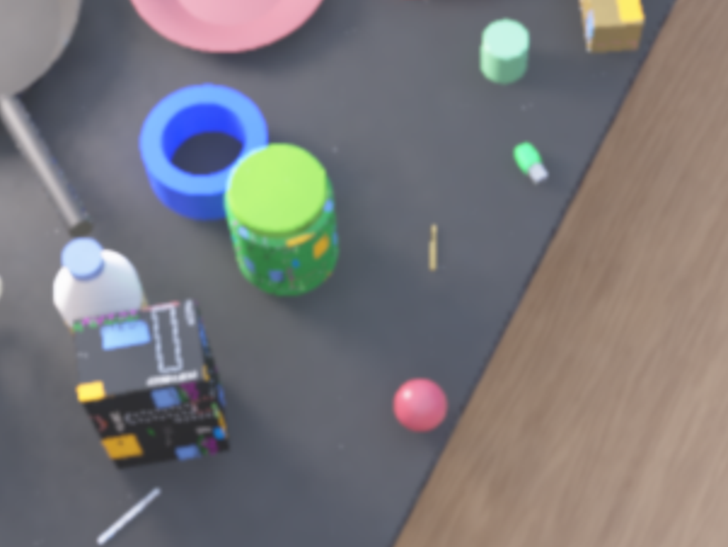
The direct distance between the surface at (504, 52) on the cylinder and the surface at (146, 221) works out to 36 centimeters.
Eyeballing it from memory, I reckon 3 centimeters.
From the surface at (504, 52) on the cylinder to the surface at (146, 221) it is 36 centimeters.
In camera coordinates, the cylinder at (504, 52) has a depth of 145 centimeters.
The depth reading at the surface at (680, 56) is 231 centimeters.
